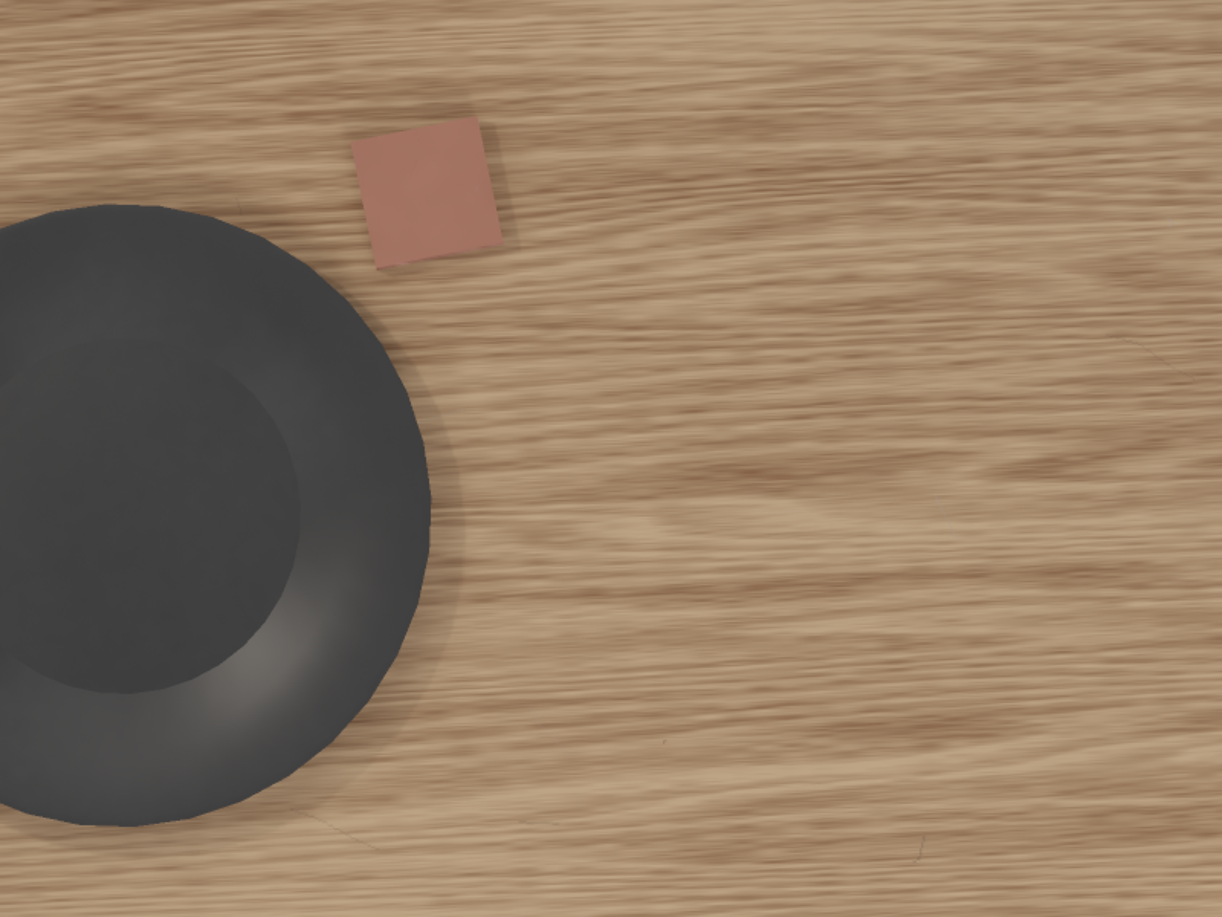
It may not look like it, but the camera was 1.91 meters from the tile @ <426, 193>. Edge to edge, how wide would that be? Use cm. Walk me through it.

Depth ~ 191.0 cm (your figure)
Edges: (365, 205), (489, 180)
Apparent size = sqrt((489 - 365)**2 + (205 - 180)**2) = 126 px
Focal length ~ 4910 px
Real size = depth * apparent size / focal length = 191.0 * 126 / 4910 = 4.9 cm
